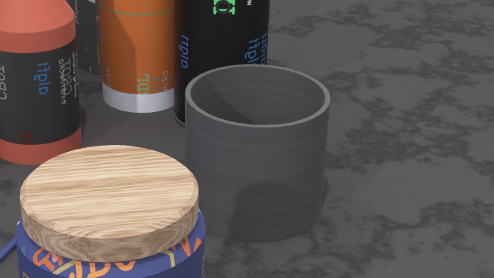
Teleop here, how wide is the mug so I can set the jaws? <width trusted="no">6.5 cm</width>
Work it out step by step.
Distance from the camera ≈ 58.8 cm
Edges: (185, 151), (325, 156)
Size in pixels = √((325 − 185)² + (156 − 151)²) = 140 px
Focal length ≈ 990 px
True size = distance from the camera × size in pixels / focal length = 58.8 × 140 / 990 = 8.3 cm
